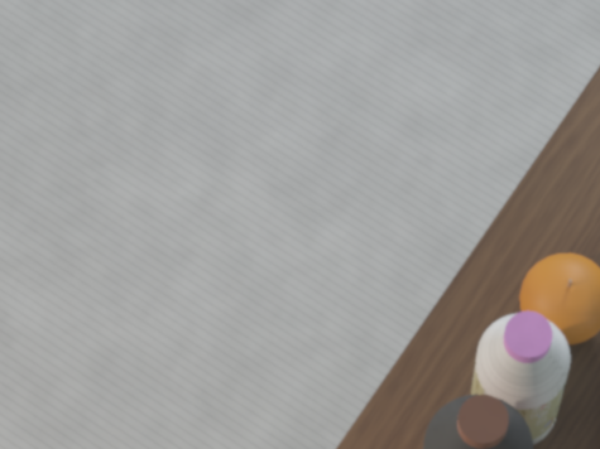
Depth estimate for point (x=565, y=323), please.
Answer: Somewhere near 5.7ft.
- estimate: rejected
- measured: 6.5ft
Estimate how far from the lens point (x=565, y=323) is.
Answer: That's given as 6.5ft.
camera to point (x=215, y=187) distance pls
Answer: 9.4ft from the camera.
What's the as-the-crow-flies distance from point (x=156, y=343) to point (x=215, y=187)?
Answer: Straight line: 0.6ft.
